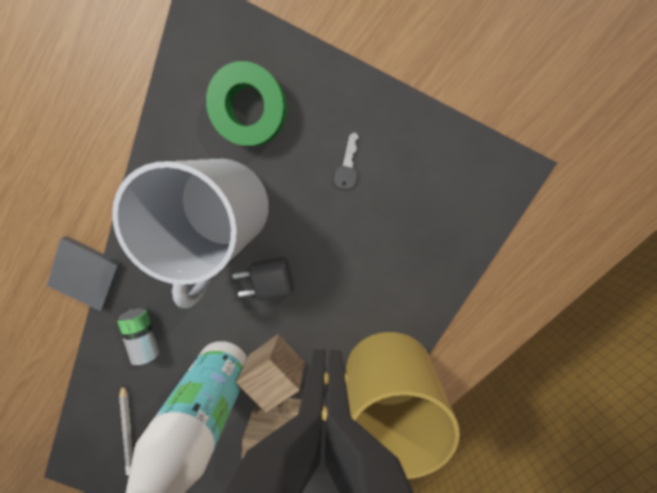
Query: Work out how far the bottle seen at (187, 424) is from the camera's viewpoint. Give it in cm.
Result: 23.8cm.
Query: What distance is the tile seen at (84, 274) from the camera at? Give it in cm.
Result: 31.2cm.
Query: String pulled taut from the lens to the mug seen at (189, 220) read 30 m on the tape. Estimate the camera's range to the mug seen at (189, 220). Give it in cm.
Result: Roughly 29.5cm. The 30 m figure must have the wrong number or unit.
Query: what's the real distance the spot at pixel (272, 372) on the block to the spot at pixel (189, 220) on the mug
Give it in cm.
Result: 16.1cm.
